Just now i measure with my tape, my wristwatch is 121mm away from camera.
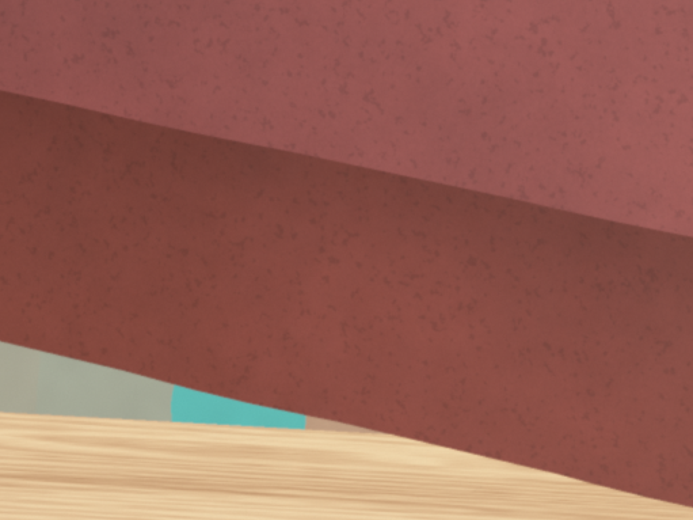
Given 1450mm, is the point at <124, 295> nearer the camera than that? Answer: yes
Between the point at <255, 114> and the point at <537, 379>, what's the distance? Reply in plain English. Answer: About 77mm.
